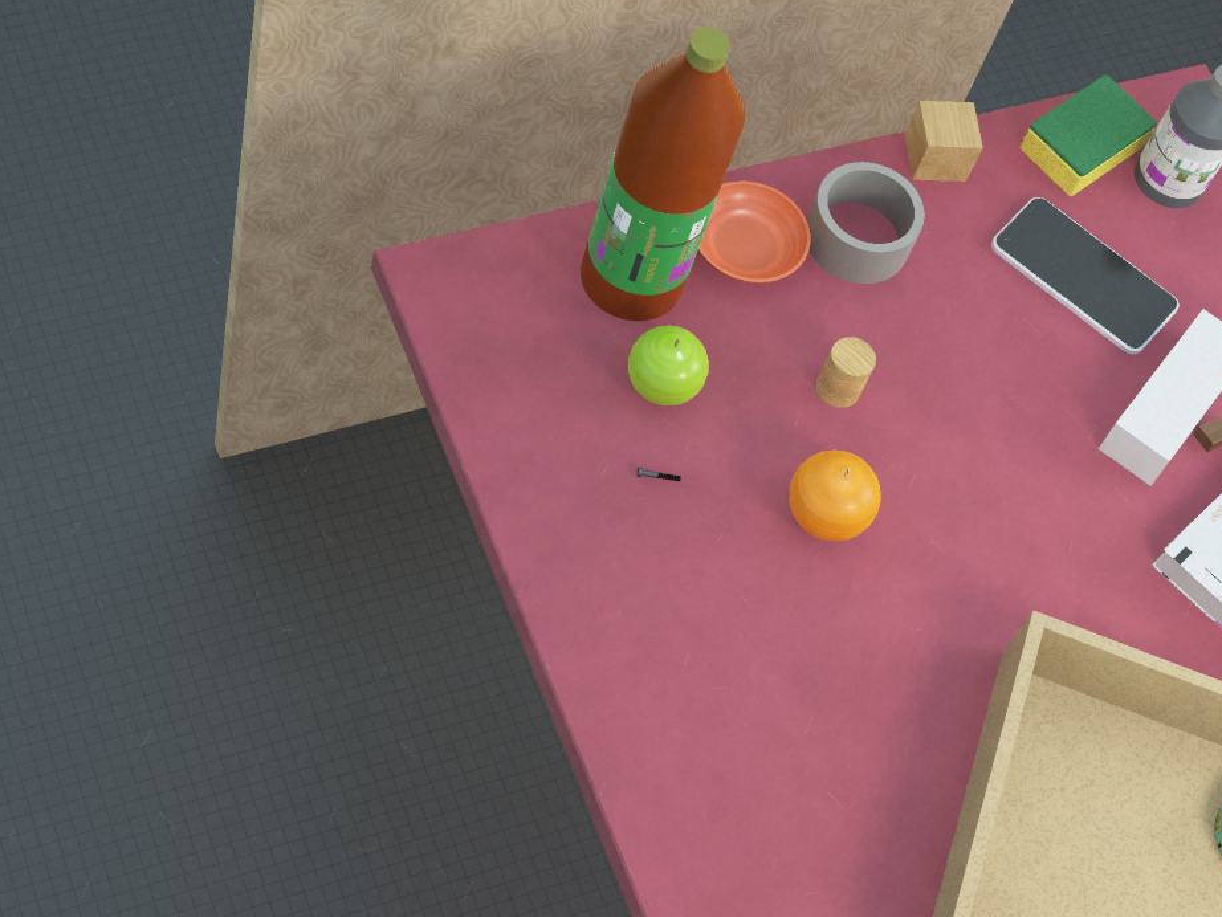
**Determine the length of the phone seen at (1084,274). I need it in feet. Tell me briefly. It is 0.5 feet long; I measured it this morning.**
0.5 feet end to end.

